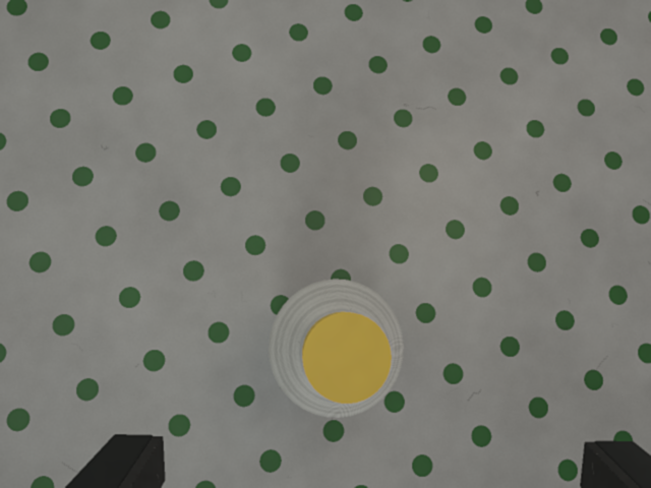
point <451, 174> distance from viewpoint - 290 mm
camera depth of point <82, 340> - 261 mm
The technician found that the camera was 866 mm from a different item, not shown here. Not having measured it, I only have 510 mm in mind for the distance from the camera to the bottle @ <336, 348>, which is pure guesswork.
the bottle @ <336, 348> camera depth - 151 mm
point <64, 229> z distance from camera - 269 mm
